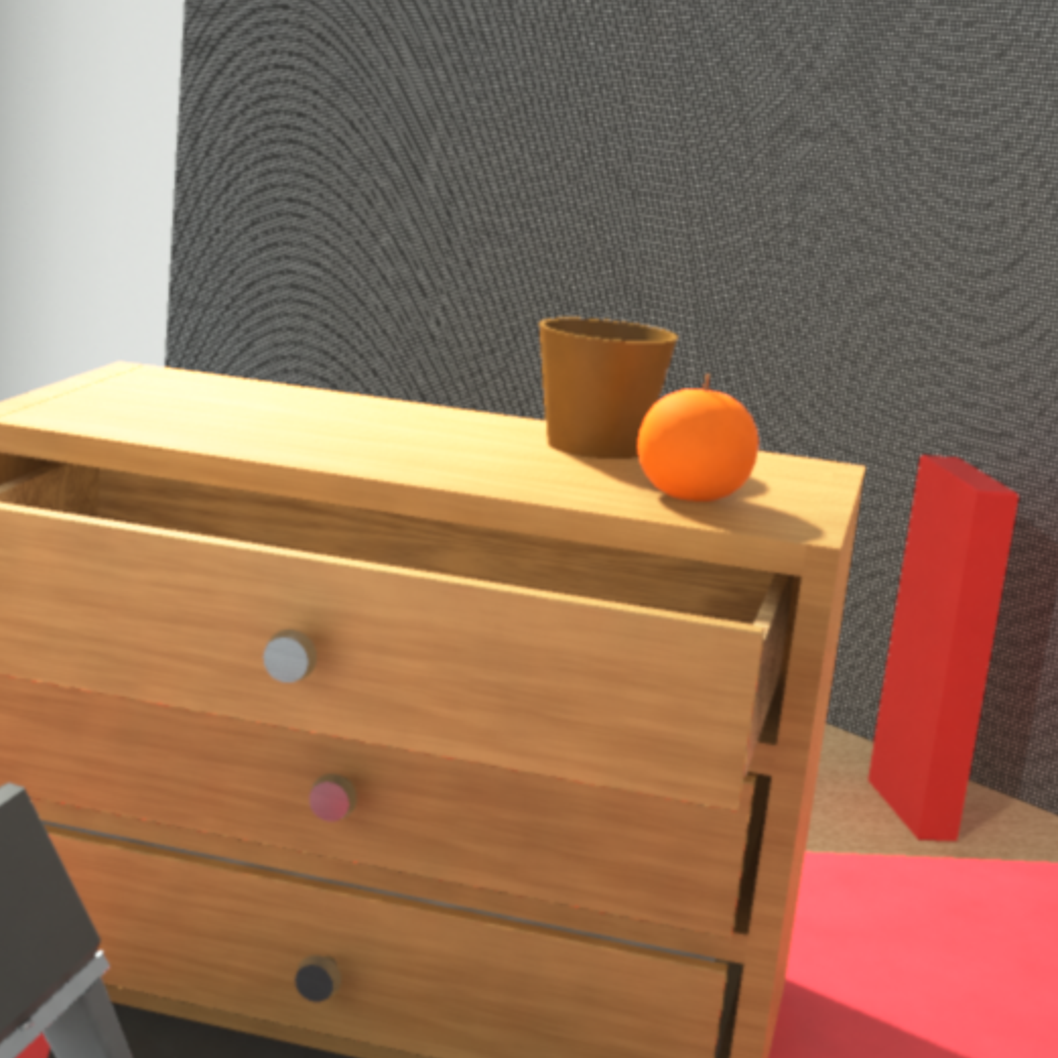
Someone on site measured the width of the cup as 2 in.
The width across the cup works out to 2 in.
